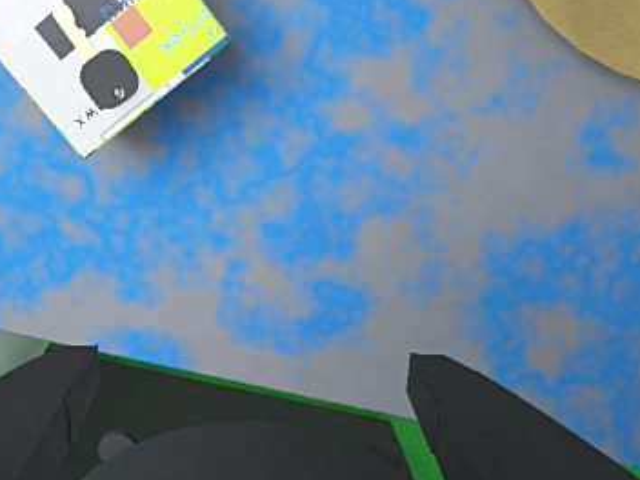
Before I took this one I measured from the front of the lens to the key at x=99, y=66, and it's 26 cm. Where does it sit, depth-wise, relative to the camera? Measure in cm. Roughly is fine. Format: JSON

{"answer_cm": 26}

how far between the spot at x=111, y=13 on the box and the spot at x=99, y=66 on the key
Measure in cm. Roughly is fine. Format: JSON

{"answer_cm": 2}

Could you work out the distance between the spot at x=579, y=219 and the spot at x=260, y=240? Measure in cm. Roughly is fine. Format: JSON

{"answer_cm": 16}

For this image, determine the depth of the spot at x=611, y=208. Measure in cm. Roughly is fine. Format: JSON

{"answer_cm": 38}

